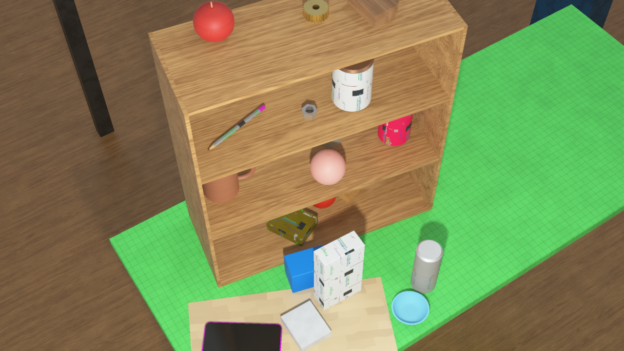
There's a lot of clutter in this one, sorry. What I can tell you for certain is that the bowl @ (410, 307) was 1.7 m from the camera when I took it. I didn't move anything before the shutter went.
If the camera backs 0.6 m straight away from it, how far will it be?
2.3 m
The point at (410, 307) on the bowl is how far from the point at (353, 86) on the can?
about 0.5 m
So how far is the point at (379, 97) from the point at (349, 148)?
about 0.2 m
